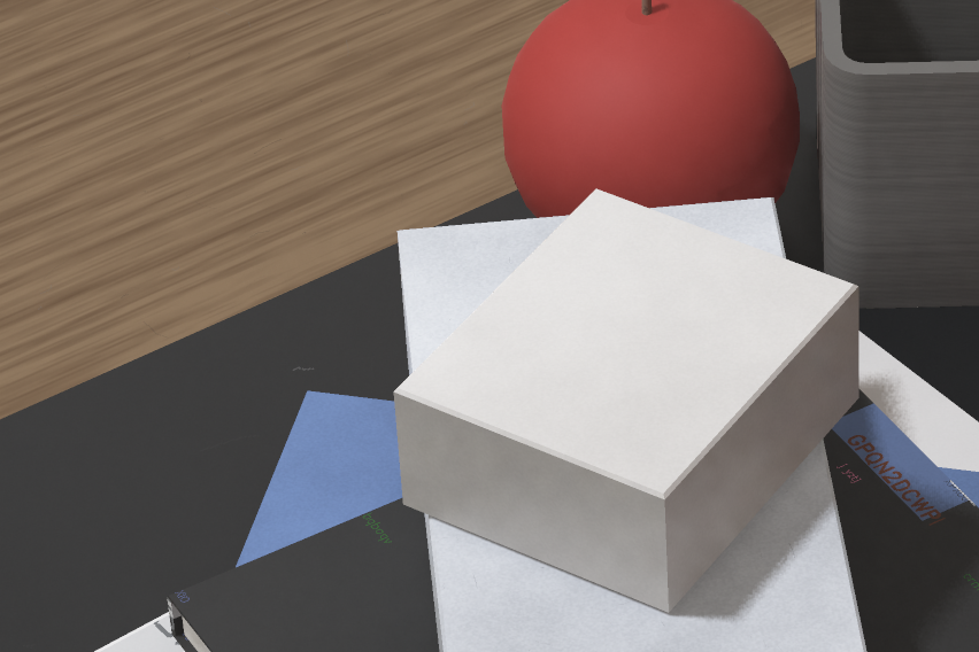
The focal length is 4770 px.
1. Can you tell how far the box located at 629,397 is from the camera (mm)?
1015mm
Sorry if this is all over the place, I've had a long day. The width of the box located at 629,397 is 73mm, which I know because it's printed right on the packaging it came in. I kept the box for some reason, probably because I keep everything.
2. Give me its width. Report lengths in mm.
73mm
